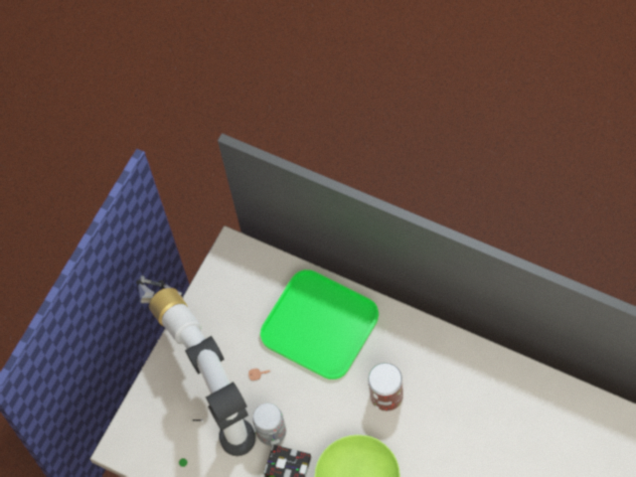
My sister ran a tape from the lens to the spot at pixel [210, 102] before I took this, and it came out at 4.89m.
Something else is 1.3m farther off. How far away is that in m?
6.19
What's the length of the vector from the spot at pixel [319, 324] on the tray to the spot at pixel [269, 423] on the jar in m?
0.3
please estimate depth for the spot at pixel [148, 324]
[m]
4.3
